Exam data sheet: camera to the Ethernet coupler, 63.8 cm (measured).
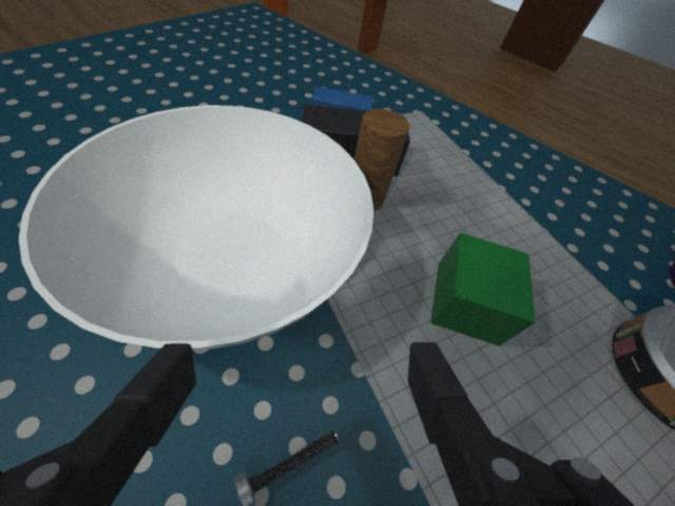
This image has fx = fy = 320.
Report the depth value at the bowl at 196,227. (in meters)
That's 0.251 metres.

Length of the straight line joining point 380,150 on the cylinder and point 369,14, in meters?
roughly 2.462 metres

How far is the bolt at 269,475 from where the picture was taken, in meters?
Close to 0.159 metres.

